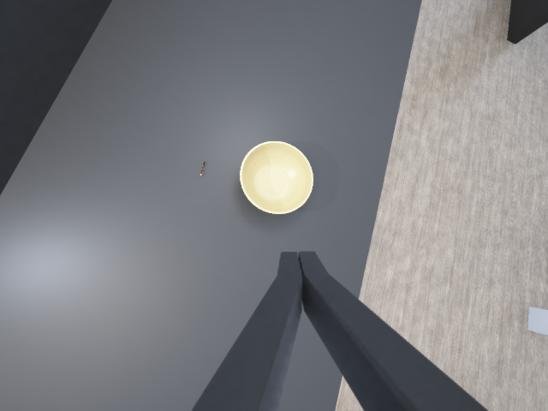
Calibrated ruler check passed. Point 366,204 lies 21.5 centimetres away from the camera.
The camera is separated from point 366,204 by 21.5 centimetres.
